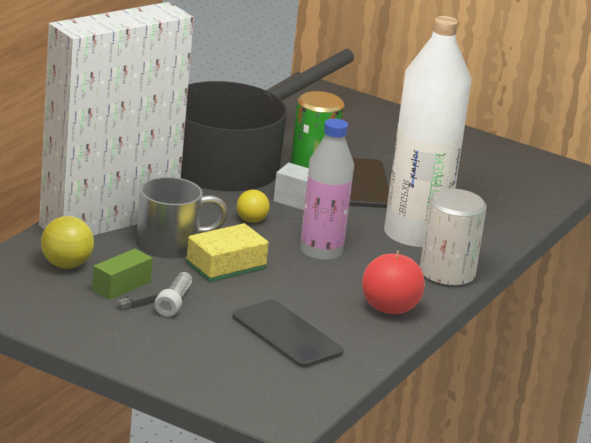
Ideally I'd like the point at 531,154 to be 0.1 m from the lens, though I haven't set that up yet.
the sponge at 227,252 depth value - 2.57 m
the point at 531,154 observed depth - 3.03 m
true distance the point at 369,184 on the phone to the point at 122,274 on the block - 0.49 m
